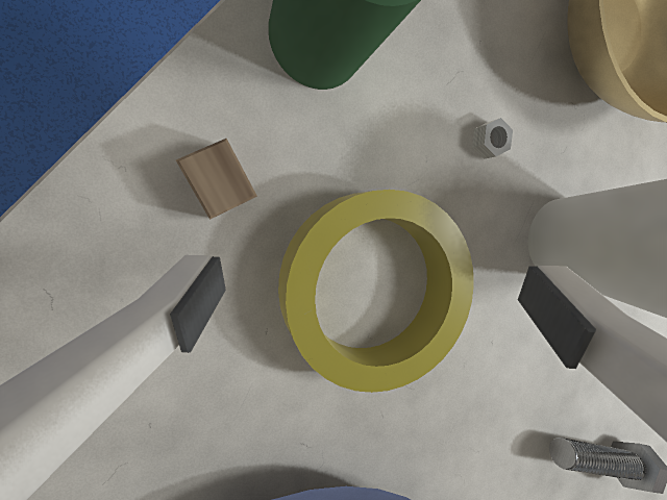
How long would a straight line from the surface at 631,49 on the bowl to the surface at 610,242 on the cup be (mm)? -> That's roughly 157mm.
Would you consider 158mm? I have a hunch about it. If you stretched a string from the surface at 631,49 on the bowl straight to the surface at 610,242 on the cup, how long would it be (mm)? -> ~157mm
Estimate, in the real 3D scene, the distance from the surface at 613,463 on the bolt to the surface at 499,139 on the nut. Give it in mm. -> Roughly 244mm in a straight line.
